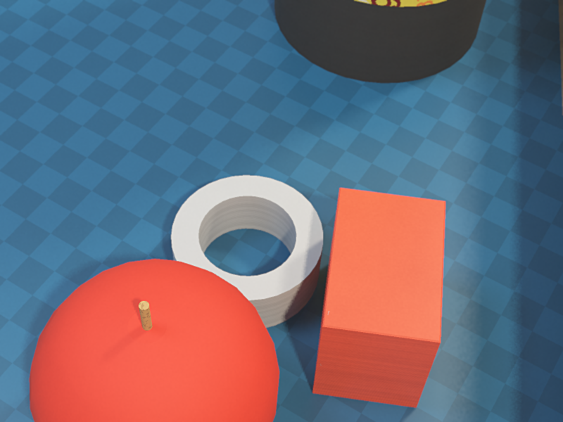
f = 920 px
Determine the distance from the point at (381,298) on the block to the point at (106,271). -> 77mm
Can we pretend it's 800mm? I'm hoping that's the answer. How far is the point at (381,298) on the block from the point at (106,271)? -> 77mm
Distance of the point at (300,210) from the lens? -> 305mm
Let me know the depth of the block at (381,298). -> 258mm
